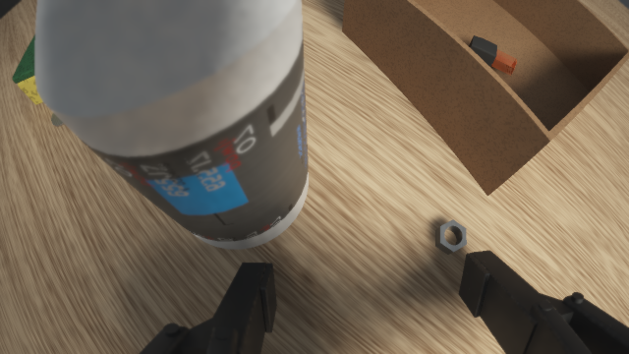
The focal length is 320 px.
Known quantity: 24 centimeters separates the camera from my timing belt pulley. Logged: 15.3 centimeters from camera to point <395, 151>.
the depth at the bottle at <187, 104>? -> 4.8 centimeters
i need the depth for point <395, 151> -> 15.3 centimeters
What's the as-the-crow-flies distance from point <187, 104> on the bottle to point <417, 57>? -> 12.6 centimeters
